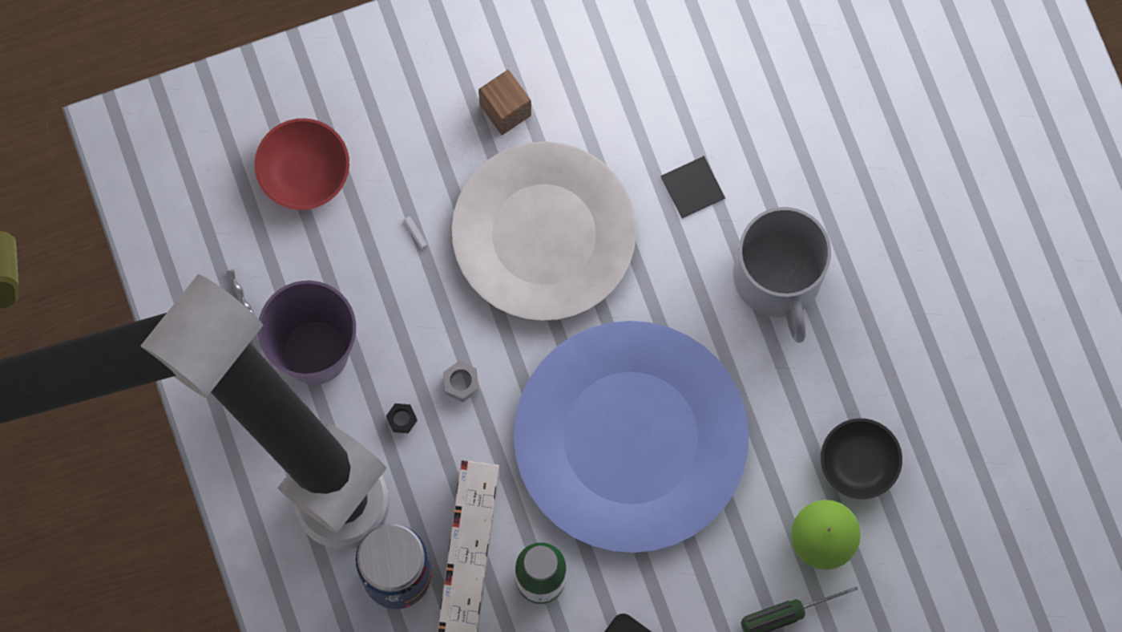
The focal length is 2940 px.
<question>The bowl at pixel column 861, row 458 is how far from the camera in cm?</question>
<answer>278 cm</answer>
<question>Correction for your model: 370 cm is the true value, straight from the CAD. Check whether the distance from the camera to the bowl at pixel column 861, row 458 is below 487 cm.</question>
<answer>Yes</answer>
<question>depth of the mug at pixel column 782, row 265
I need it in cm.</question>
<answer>375 cm</answer>
